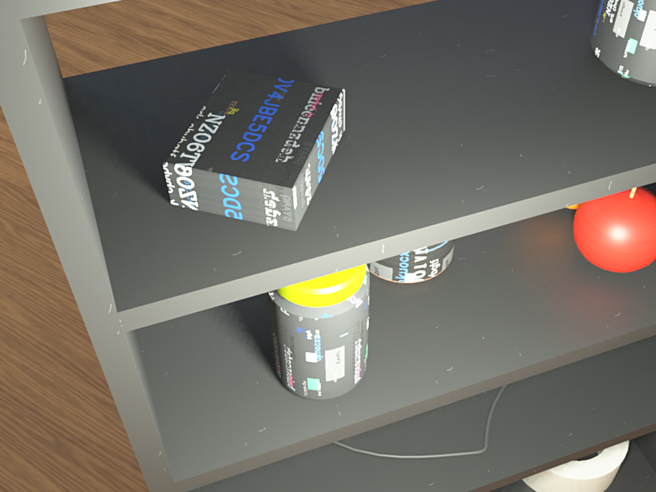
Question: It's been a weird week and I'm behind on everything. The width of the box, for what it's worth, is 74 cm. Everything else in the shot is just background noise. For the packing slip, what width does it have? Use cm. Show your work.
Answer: 74 cm can't be right, so I'll go by the picture.
Depth ≈ 40.9 cm
Opposite edges: (186, 131), (328, 162)
Size in pixels = sqrt((328 - 186)^2 + (162 - 131)^2) = 145 px
Focal length ≈ 800 px
Physical size = depth * size in pixels / focal length = 40.9 * 145 / 800 = 7.4 cm
